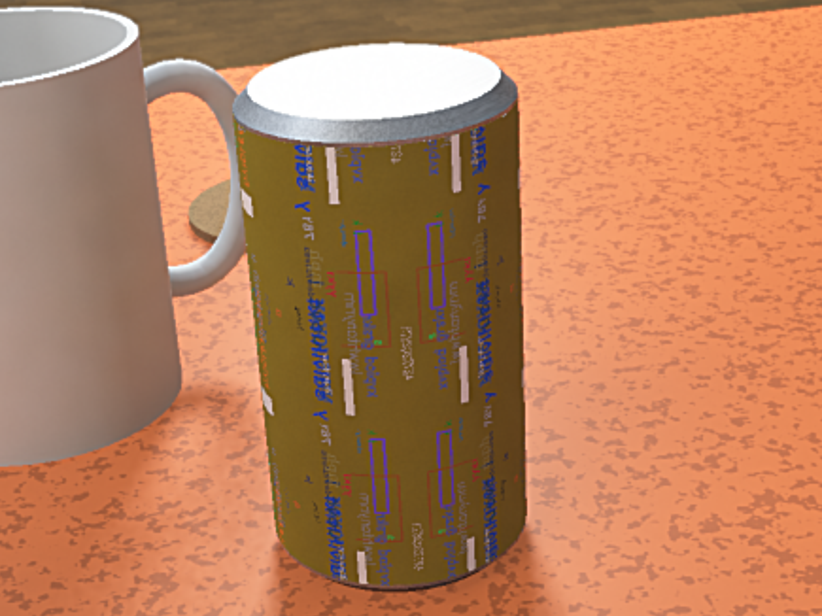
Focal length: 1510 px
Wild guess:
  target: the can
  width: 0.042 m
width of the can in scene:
0.063 m.
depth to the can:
0.335 m.
